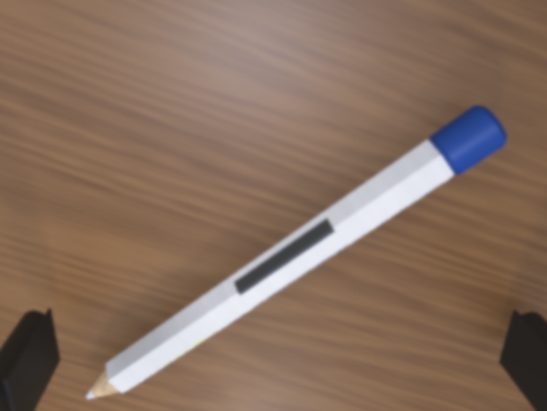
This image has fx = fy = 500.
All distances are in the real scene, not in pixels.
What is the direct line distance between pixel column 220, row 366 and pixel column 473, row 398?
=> 6.5 cm
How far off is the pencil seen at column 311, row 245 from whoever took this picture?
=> 10.2 cm
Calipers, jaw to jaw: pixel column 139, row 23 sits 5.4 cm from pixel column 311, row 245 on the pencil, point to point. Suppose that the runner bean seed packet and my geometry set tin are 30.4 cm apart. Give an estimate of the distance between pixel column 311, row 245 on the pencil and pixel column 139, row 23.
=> 5.4 cm
